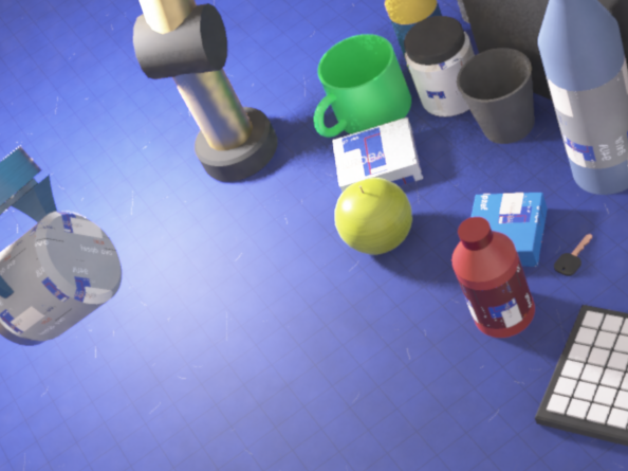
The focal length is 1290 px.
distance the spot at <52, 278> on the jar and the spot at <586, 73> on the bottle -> Around 0.518 m
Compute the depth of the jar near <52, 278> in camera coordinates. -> Around 1.039 m
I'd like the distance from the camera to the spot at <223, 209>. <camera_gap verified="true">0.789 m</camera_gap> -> 0.789 m
